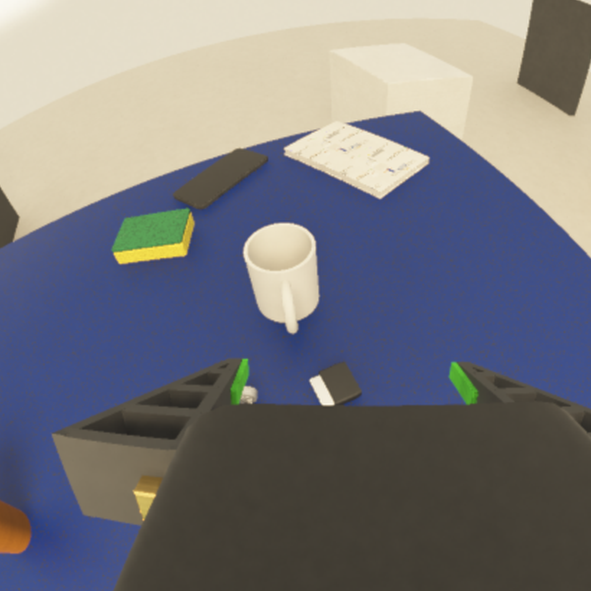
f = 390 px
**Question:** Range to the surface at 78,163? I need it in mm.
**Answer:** 2279 millimeters

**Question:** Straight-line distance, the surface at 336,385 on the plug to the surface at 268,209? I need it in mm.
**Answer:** 278 millimeters

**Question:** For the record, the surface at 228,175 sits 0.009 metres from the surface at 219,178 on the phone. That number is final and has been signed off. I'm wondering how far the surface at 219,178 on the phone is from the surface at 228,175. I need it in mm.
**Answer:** 9 millimeters

